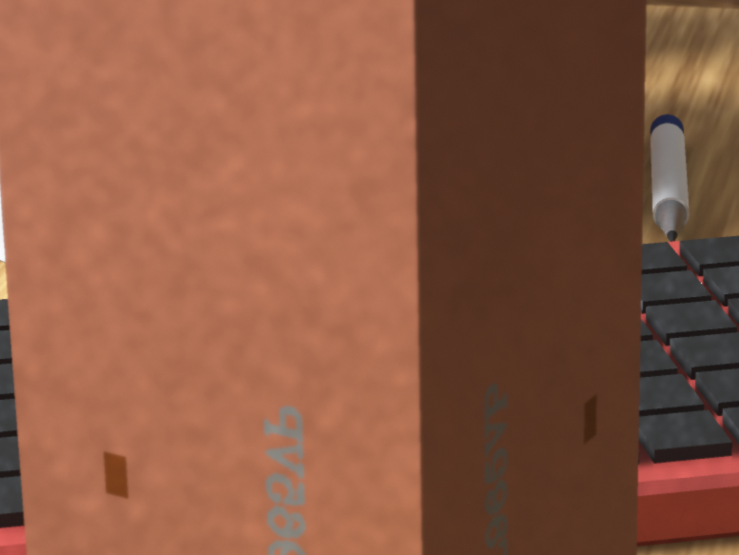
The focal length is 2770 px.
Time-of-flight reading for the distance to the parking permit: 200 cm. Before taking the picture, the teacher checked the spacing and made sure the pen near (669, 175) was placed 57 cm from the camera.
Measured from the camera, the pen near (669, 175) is 57 cm away.
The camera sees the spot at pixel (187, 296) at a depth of 30 cm.
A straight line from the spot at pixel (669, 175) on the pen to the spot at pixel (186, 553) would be 27 cm long.
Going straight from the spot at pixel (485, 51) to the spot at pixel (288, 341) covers 4 cm.
